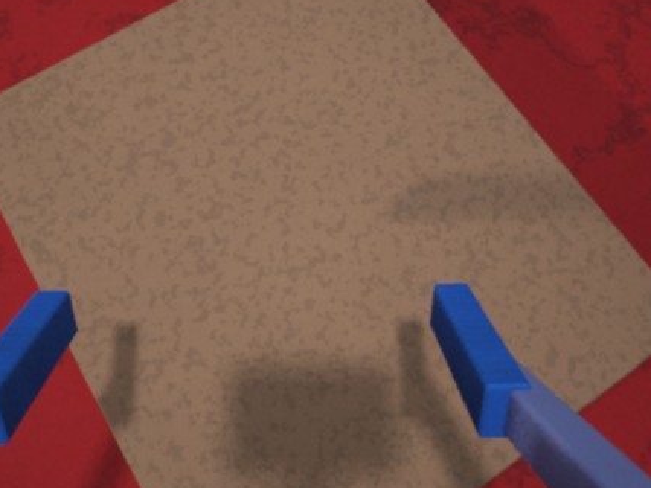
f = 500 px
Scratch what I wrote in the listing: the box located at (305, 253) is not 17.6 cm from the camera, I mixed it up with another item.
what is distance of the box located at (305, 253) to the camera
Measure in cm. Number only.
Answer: 20.3
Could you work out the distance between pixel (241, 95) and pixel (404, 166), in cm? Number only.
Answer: 7.8
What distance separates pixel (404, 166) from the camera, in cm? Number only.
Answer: 21.4
